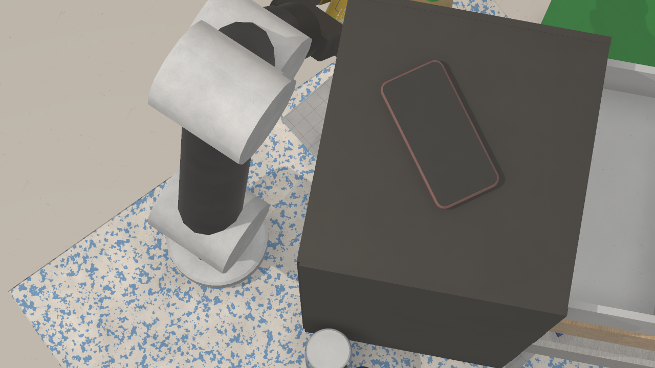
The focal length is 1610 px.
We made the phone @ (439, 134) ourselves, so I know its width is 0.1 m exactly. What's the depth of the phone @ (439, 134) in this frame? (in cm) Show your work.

True size = 10.0 cm (given)
Endpoints: (409, 149), (470, 119)
Size in pixels = sqrt((470 - 409)^2 + (149 - 119)^2) = 68 px
Depth = focal length * true size / size in pixels = 1610 * 10.0 / 68 = 236.8 cm
